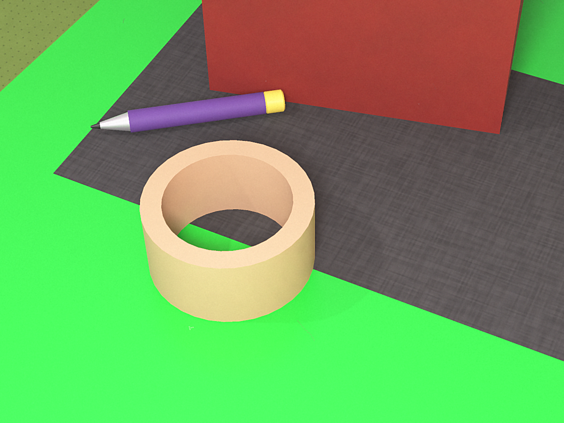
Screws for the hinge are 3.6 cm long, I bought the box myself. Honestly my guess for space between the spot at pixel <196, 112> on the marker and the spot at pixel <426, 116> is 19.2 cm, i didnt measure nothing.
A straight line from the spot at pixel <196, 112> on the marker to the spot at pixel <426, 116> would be 15.3 cm long.
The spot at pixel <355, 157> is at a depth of 76.2 cm.
